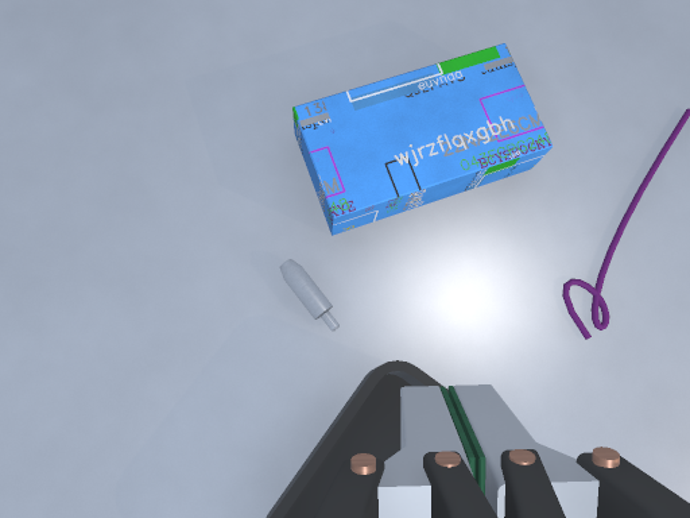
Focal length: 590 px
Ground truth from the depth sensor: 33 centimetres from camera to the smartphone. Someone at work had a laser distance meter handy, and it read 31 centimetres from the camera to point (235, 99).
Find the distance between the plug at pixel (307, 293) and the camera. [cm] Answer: 28
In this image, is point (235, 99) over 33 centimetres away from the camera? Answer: no
